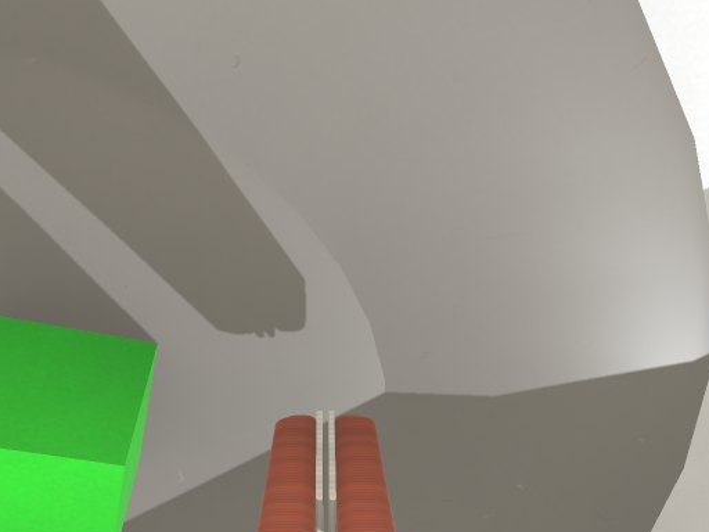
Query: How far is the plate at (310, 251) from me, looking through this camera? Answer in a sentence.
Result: The plate at (310, 251) is at a depth of 0.119 metres.
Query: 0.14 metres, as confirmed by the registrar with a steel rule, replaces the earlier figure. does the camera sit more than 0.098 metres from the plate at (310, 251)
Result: Yes.
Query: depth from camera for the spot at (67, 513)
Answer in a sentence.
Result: The depth of the spot at (67, 513) is 0.124 metres.
